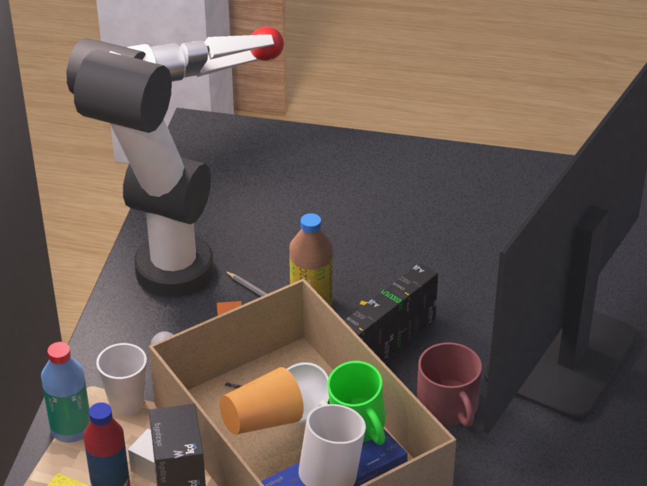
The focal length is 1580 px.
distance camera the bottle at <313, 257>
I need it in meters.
Approximately 2.38 m.
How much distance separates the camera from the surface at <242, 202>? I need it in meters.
About 2.68 m from the camera.
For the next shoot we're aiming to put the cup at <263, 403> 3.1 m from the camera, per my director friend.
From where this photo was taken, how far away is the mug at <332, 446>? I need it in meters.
Depth: 2.04 m.
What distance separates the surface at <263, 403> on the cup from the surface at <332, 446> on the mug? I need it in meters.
Estimated: 0.15 m.
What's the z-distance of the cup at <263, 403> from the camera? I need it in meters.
The camera is 2.15 m from the cup at <263, 403>.
